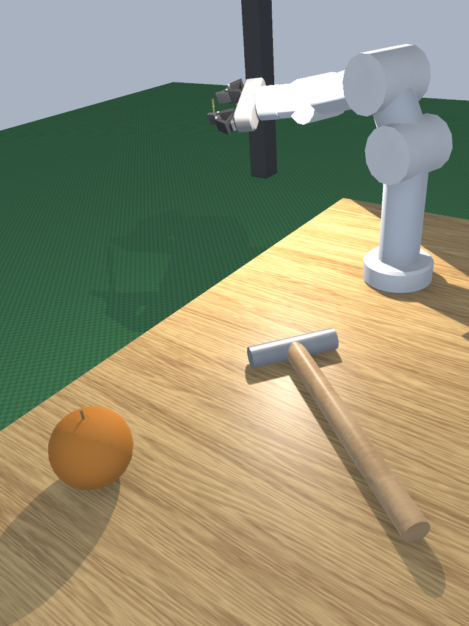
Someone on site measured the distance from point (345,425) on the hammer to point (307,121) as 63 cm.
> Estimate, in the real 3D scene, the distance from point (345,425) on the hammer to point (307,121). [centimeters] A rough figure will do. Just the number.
63
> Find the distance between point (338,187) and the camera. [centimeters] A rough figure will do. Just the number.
297
